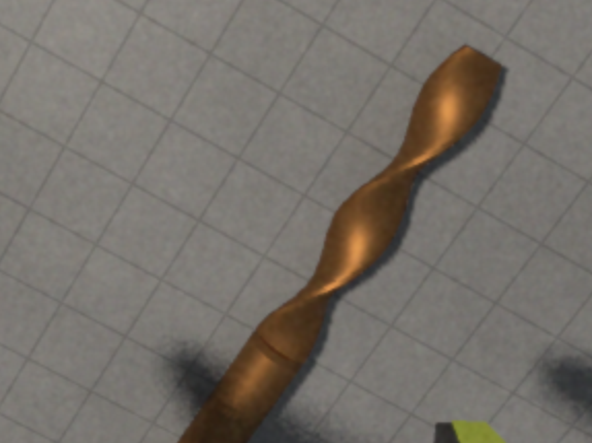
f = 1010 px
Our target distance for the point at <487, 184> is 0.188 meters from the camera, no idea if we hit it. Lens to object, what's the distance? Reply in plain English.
Looks like 0.21 meters.
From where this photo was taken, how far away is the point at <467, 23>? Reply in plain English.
Close to 0.198 meters.
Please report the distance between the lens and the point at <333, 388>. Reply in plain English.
I'd estimate 0.226 meters.
